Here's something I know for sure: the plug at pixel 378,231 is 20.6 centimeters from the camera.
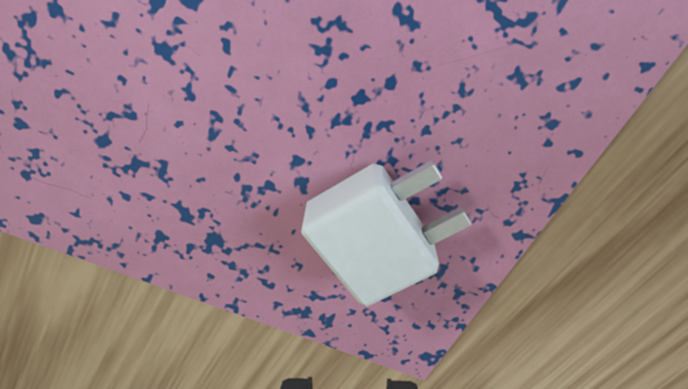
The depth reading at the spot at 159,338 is 27.8 centimeters.
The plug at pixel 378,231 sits 20.6 centimeters from the camera.
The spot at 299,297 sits 25.9 centimeters from the camera.
